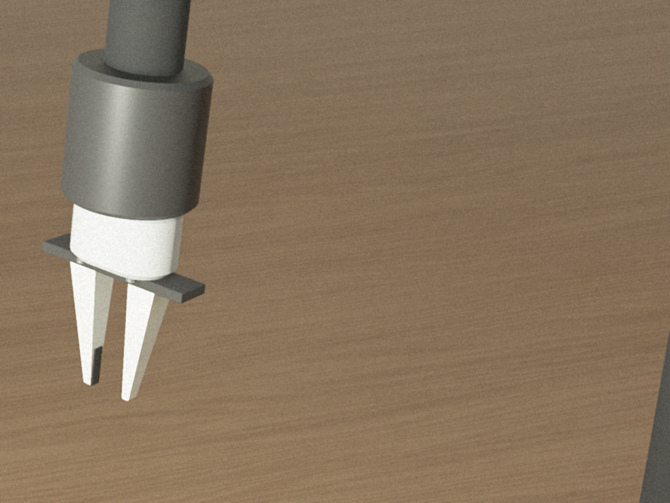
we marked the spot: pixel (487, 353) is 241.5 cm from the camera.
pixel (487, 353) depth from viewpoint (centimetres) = 241.5
